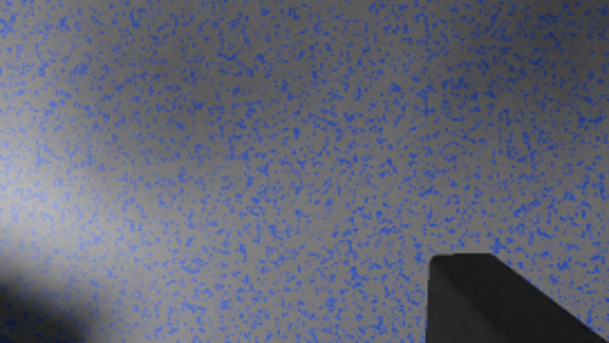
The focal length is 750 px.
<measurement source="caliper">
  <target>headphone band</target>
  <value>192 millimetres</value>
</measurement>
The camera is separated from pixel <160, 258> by 176 millimetres.
